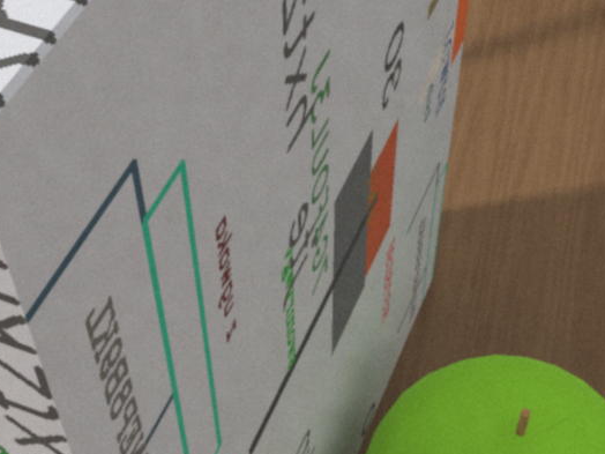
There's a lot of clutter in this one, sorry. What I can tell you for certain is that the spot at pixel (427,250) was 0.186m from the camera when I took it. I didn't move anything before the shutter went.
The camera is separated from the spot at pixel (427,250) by 0.186m.
